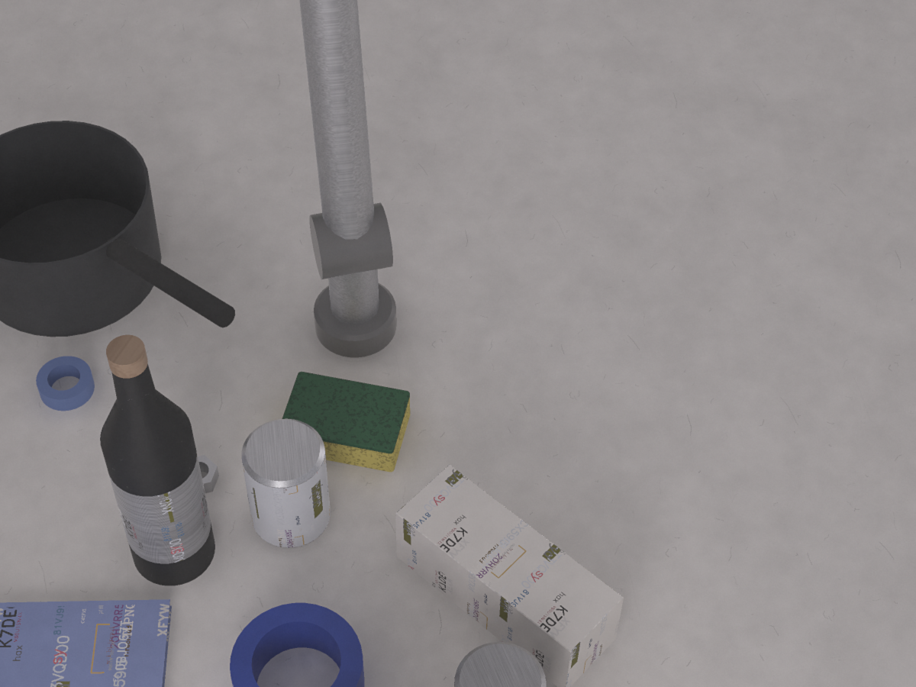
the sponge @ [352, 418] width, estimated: 0.08 meters
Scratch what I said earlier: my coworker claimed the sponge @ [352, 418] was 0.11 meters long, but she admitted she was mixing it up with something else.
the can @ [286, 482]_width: 0.07 meters
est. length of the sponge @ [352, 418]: 0.12 meters
